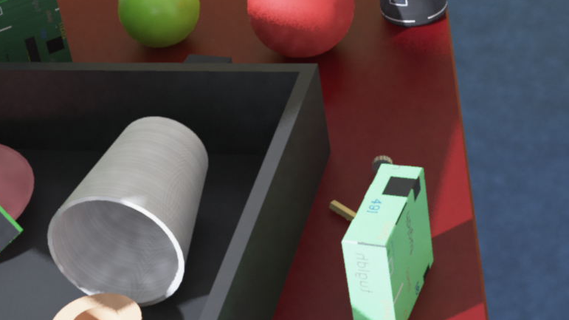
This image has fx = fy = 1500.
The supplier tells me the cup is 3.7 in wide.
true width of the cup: 3.7 in
